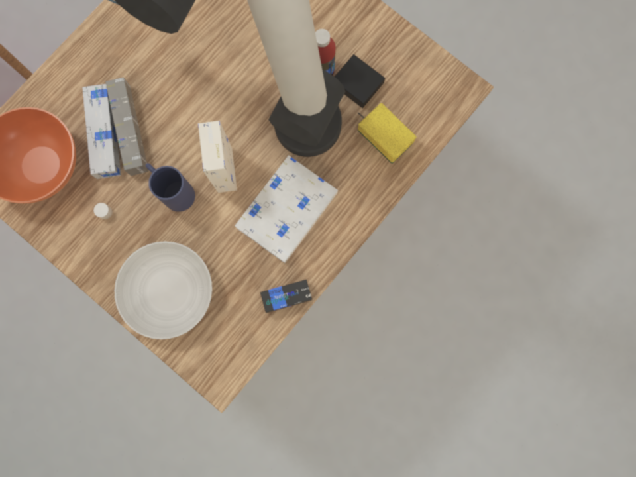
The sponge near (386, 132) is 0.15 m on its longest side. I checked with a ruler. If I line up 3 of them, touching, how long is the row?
0.45 m.
